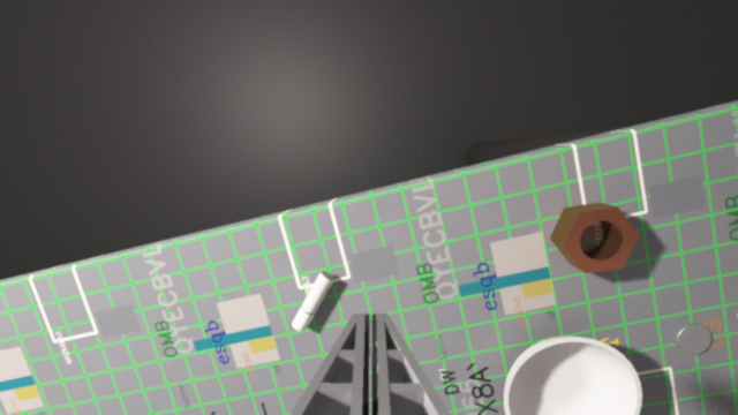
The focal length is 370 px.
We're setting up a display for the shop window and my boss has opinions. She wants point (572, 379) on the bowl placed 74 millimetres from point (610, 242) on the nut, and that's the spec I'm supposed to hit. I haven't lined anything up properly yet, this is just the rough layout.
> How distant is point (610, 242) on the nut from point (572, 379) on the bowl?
~100 millimetres
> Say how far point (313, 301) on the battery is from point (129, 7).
1362 millimetres or so.
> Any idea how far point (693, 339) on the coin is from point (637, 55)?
Roughly 1150 millimetres in a straight line.
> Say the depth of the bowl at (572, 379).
253 millimetres, roughly.
